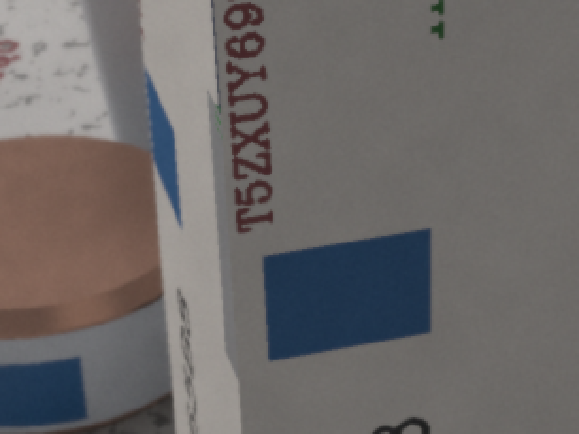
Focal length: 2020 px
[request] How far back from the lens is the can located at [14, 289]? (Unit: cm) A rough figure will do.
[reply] 44cm
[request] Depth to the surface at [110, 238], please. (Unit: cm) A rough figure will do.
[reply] 46cm
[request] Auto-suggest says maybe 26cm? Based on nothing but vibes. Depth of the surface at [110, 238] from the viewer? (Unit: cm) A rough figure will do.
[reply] 46cm
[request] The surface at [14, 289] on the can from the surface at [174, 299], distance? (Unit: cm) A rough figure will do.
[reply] 10cm
